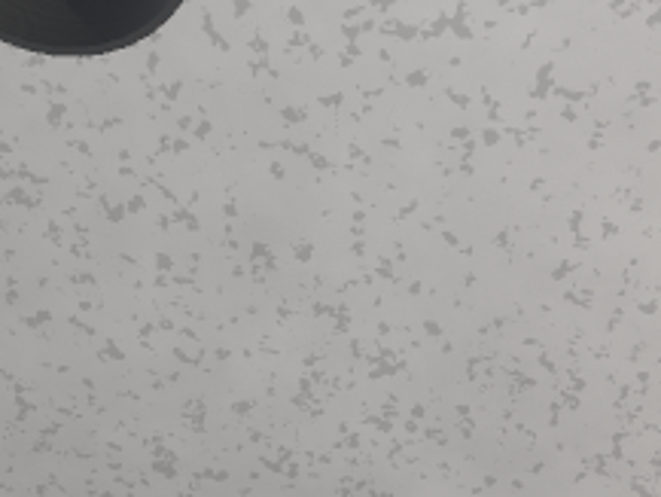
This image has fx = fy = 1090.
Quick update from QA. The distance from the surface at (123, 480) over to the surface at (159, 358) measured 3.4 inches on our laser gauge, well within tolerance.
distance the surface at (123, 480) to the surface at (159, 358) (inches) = 3.4
